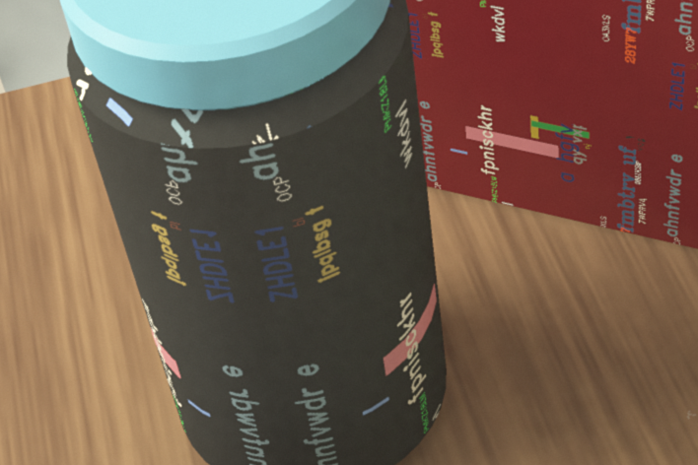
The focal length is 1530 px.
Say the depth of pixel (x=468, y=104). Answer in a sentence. The depth is 15.6 inches.
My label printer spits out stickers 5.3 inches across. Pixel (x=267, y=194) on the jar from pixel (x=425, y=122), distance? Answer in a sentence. It's about 5.2 inches.
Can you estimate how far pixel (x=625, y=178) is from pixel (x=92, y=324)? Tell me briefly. Looks like 5.7 inches.
